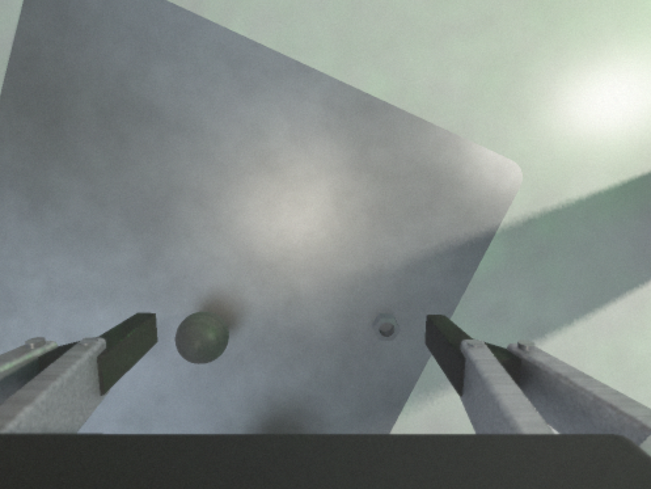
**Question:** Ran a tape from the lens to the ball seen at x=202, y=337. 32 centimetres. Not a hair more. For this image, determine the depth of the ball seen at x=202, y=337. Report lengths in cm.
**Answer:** 32

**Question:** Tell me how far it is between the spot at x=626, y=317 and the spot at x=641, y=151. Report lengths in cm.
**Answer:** 15.9

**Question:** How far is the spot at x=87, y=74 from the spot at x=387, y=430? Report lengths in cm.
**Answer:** 44

